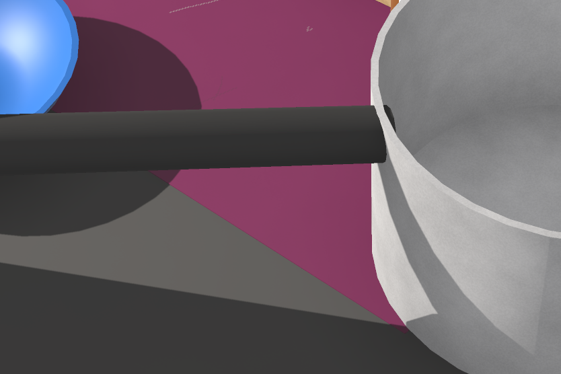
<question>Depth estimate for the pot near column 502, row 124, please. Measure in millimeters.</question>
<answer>805</answer>
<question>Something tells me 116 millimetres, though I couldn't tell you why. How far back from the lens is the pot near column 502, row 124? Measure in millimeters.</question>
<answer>805</answer>
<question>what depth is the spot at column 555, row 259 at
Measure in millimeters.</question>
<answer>644</answer>
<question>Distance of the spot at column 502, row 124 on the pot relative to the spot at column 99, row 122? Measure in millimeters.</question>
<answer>223</answer>
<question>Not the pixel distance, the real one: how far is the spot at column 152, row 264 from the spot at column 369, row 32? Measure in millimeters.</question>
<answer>171</answer>
